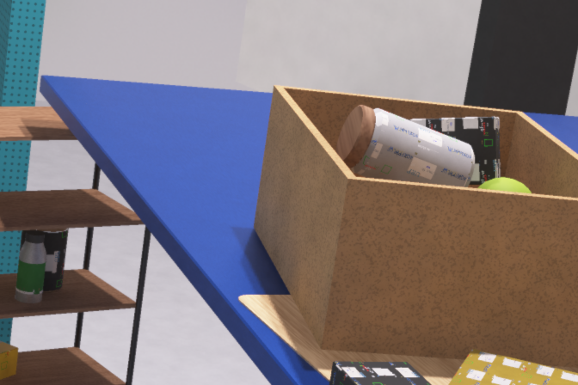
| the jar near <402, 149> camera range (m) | 1.79 |
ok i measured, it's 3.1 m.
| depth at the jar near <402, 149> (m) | 3.1 |
